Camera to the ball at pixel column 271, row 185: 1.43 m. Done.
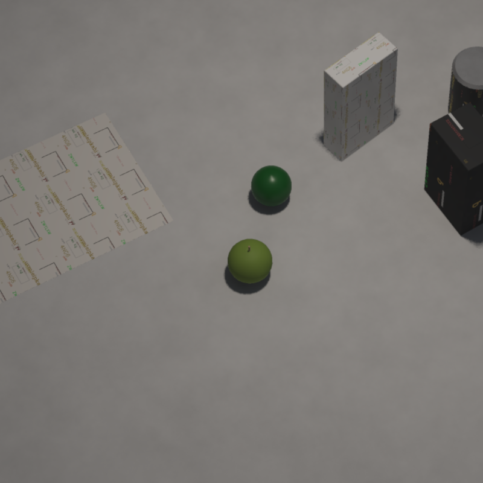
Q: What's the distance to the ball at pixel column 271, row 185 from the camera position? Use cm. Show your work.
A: Depth ~ 143.0 cm (as stated)
There's nothing to calculate: the depth is 143.0 cm.
